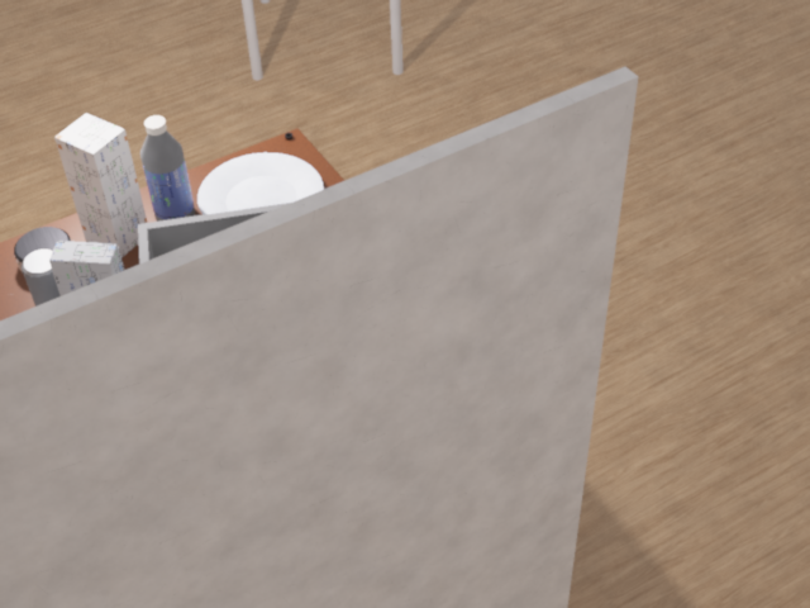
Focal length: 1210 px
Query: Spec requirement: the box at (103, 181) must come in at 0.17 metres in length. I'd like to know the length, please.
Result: I'd put the box at (103, 181) at 0.22 metres.
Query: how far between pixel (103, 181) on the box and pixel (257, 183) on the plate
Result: Estimated: 0.29 metres.
